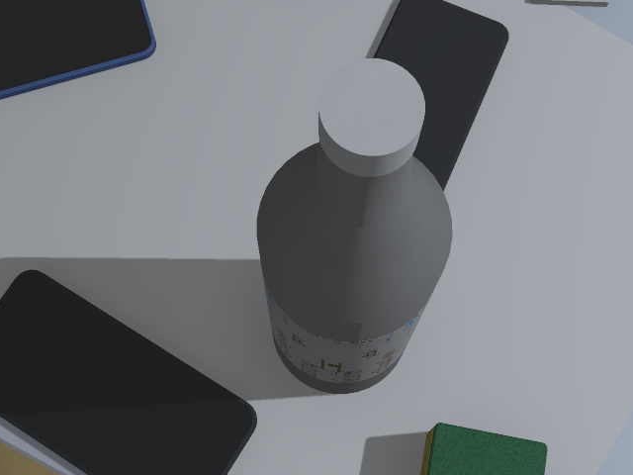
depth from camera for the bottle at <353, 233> 35cm
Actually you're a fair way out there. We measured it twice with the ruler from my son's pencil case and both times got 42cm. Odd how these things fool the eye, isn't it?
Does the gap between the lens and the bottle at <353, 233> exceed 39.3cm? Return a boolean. true
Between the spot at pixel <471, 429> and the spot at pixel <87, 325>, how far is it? 25.8cm
